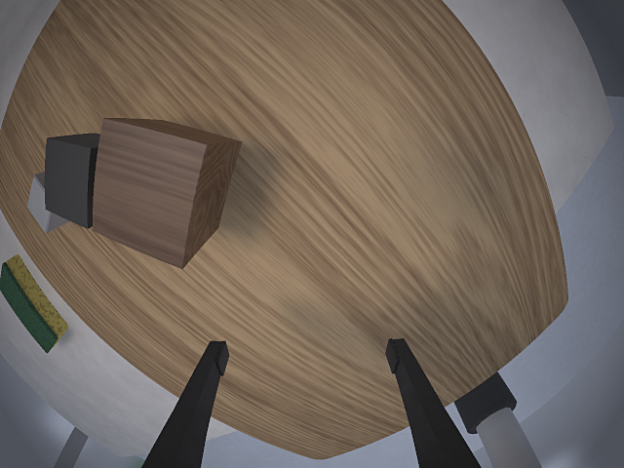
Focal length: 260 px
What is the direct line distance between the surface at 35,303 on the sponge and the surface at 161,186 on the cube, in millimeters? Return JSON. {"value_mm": 274}
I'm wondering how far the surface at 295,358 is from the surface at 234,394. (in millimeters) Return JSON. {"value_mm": 90}
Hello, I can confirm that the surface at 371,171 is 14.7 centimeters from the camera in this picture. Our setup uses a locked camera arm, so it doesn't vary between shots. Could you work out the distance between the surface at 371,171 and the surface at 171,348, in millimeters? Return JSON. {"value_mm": 223}
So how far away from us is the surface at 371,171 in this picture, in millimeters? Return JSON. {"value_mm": 147}
